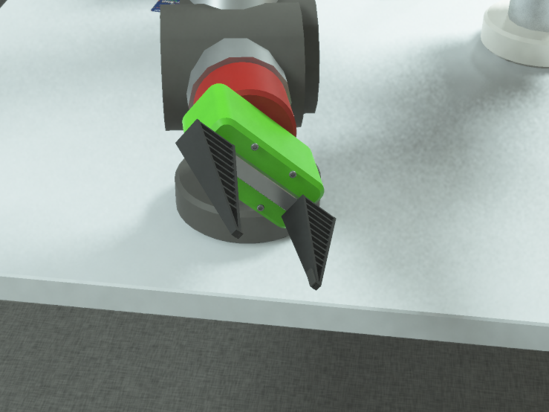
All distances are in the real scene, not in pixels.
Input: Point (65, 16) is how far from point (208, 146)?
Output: ~72.5 centimetres
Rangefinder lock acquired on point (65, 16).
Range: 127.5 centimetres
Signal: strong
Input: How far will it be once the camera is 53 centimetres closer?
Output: 74.5 centimetres
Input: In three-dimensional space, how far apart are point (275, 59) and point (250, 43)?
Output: ~2.3 centimetres
